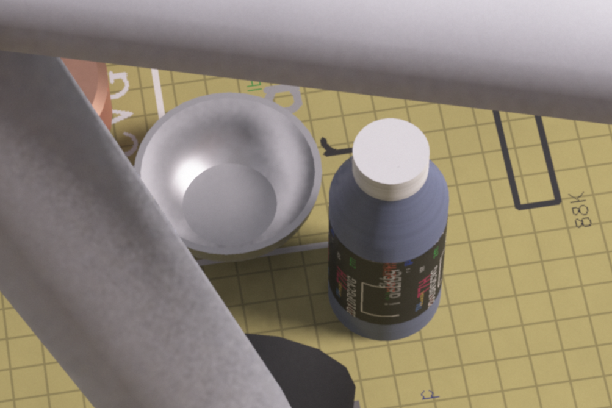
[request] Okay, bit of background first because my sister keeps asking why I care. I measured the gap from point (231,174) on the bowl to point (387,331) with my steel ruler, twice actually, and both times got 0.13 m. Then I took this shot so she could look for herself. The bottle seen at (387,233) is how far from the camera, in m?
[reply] roughly 1.27 m
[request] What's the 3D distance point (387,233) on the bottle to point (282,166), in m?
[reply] roughly 0.15 m
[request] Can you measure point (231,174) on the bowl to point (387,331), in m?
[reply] 0.13 m
